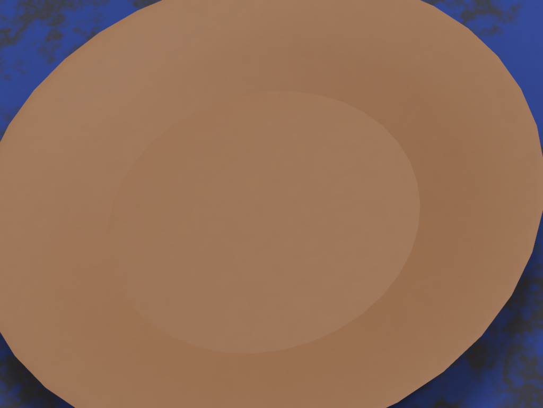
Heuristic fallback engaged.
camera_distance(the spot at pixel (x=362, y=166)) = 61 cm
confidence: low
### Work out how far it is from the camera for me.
The camera depth at the spot at pixel (x=362, y=166) is 47.5 cm.

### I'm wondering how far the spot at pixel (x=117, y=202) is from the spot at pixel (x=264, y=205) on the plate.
Straight-line distance, the spot at pixel (x=264, y=205) on the plate to the spot at pixel (x=117, y=202): 5 cm.

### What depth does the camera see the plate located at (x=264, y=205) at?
Along the camera's viewing axis, the plate located at (x=264, y=205) is 47.3 cm out.

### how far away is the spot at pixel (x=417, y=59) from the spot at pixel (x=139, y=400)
The spot at pixel (x=139, y=400) and the spot at pixel (x=417, y=59) are 14.9 cm apart.

